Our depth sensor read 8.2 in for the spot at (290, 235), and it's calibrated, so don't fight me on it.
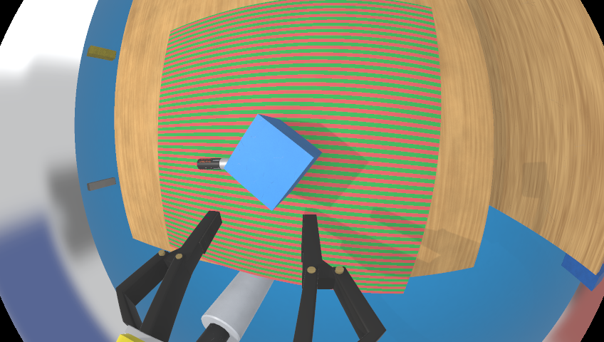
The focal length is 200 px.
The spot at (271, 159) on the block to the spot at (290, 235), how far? It comes to 3.9 in.
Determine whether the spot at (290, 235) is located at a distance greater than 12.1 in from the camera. nope
